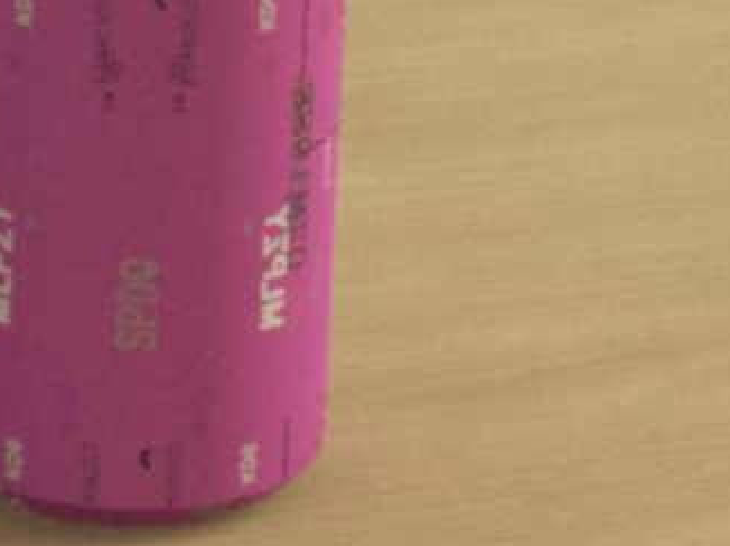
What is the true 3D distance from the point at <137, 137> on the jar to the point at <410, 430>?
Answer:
about 101 mm
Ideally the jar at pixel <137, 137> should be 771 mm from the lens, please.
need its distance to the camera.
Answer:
about 747 mm
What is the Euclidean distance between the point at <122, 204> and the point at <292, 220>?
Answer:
about 31 mm
